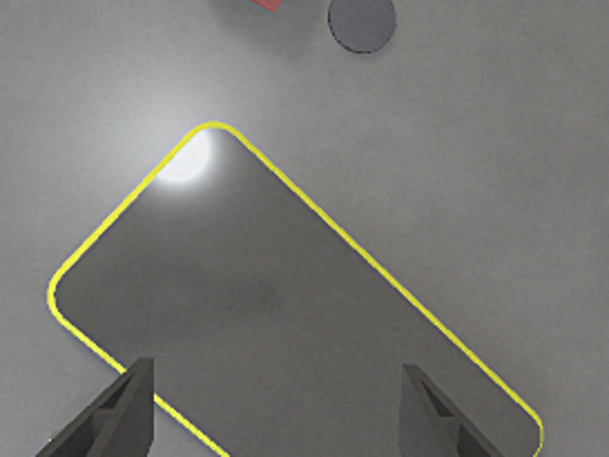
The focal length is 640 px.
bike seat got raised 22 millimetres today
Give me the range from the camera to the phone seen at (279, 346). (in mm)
Maybe 200 millimetres.

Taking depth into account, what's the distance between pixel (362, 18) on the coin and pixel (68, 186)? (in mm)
Roughly 108 millimetres in a straight line.

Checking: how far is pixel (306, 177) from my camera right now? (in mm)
The depth is 208 millimetres.

